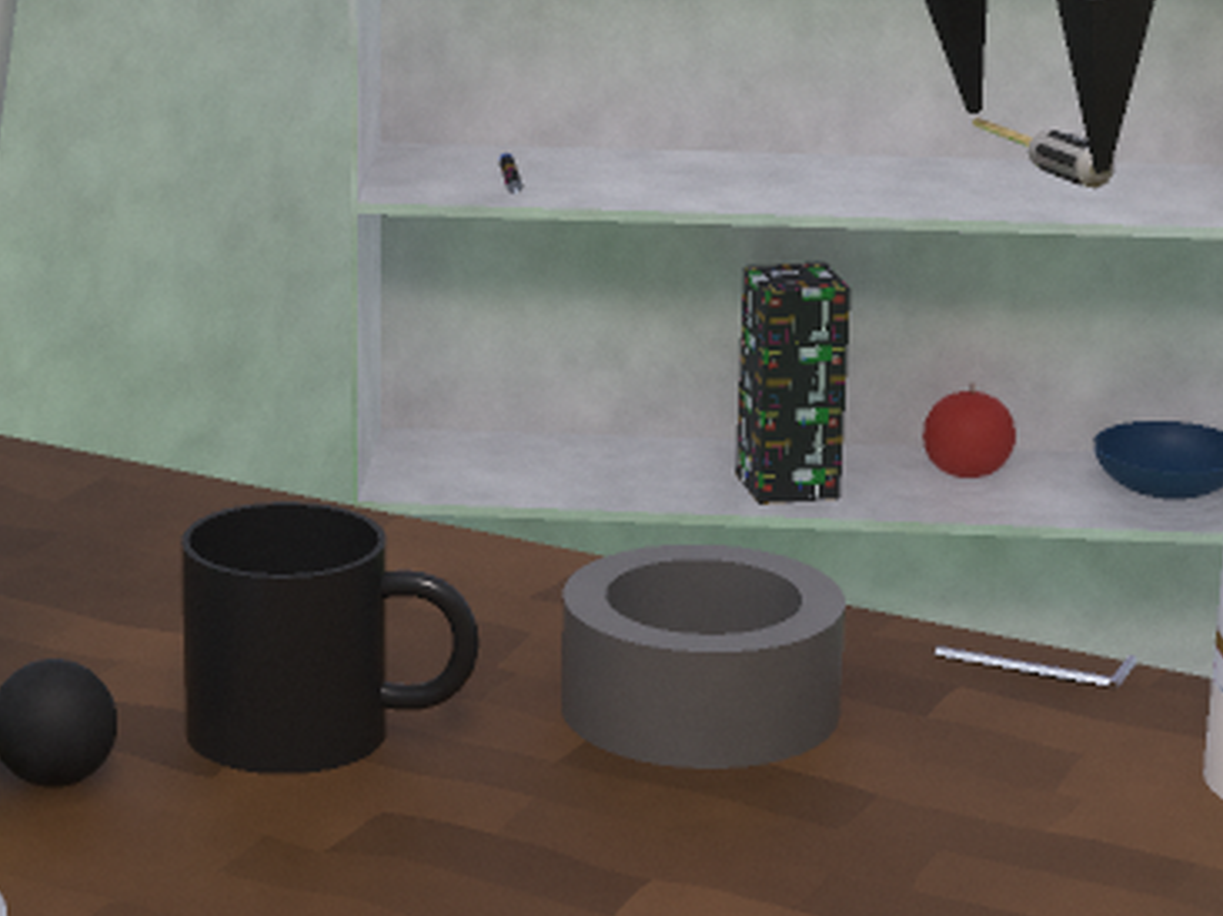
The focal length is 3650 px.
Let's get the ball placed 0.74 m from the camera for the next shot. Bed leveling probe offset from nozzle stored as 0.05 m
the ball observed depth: 1.34 m
